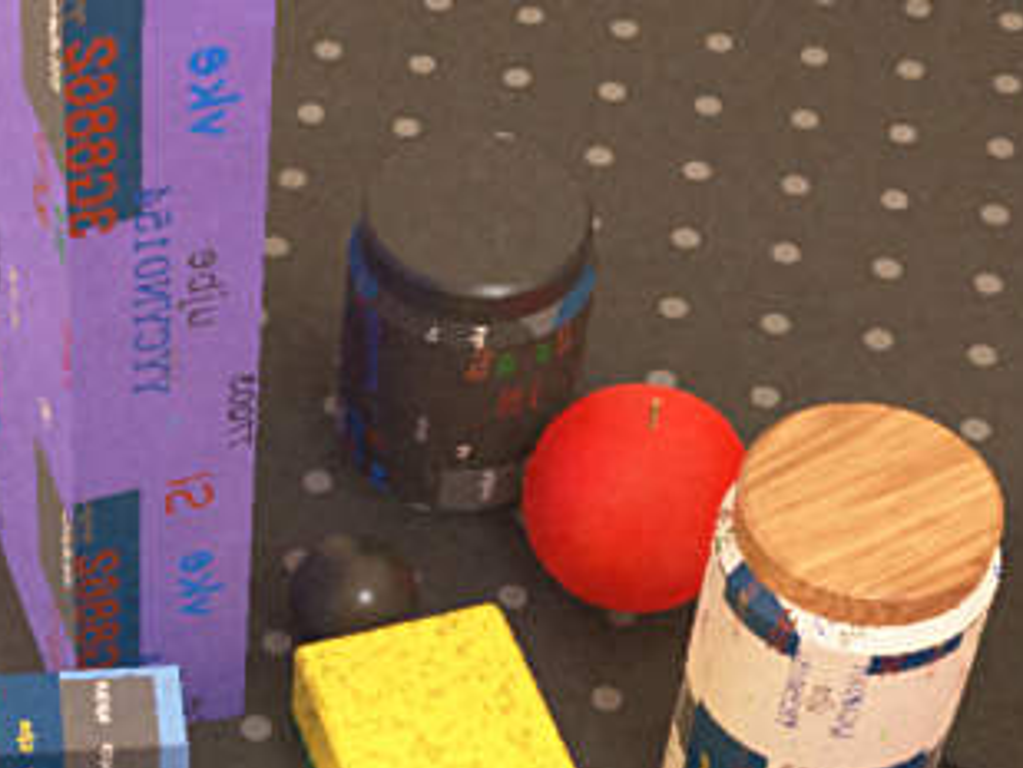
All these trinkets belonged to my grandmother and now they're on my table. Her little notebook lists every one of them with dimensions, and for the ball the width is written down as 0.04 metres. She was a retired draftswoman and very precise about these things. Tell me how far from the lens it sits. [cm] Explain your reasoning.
Physical size = 4.0 cm (from the question)
Edge pixels: (289, 598), (412, 570)
Size in the image = √((412 - 289)² + (598 - 570)²) = 126 px
Focal length ≈ 3260 px
Depth = focal length × physical size / size in the image = 3260 × 4.0 / 126 = 103.5 cm
